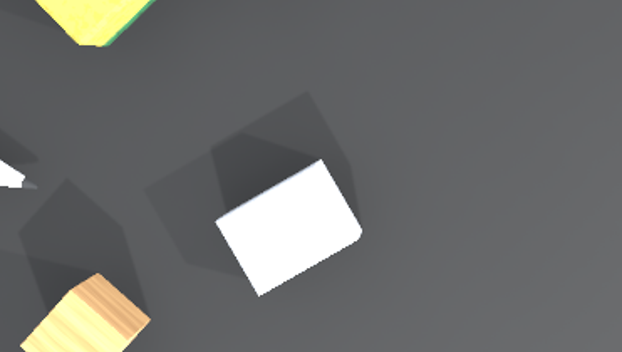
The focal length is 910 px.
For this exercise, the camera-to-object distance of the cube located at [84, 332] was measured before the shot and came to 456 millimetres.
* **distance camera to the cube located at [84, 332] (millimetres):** 456
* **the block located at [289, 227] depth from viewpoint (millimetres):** 449
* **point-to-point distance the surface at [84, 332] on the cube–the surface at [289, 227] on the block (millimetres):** 108
